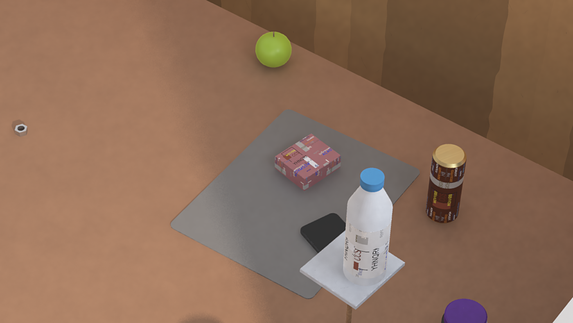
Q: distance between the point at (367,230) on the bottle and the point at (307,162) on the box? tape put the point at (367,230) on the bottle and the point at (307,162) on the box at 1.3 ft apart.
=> 1.3 ft
